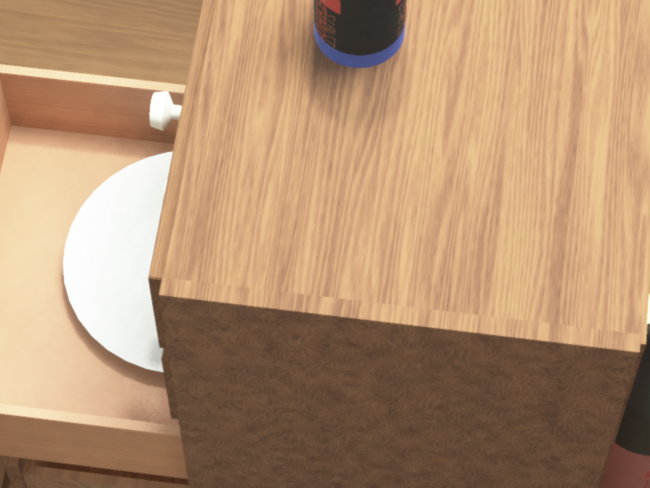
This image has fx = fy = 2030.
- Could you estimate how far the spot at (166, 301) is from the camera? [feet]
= 4.2
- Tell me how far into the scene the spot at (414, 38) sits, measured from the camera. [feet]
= 4.5
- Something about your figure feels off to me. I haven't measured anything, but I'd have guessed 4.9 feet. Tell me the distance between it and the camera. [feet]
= 4.5
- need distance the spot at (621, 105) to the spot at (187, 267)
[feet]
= 1
